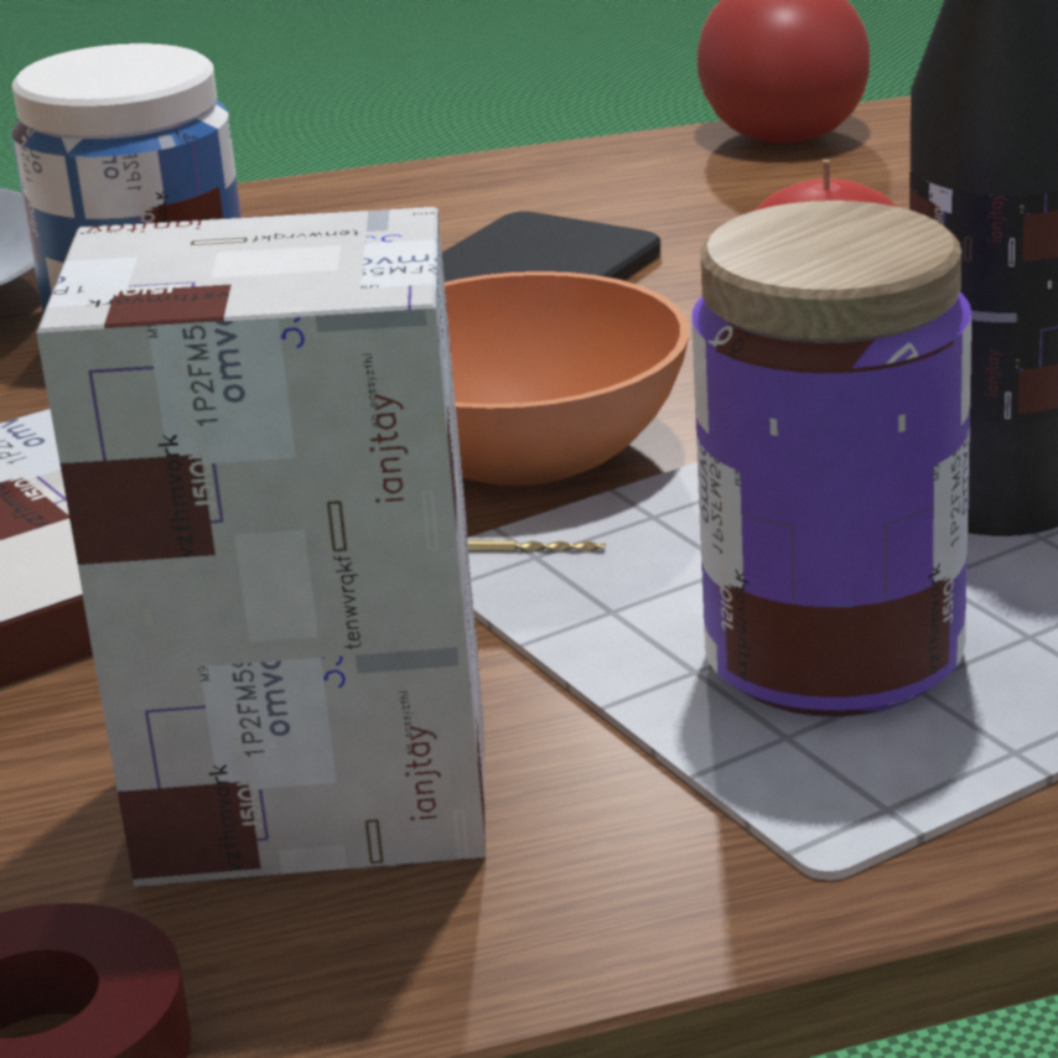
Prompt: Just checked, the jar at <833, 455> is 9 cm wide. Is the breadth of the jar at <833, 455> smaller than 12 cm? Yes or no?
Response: Yes.

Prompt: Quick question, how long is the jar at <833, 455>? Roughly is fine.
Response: It's 17 cm long.

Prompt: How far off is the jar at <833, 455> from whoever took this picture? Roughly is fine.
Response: It's 78 cm away.

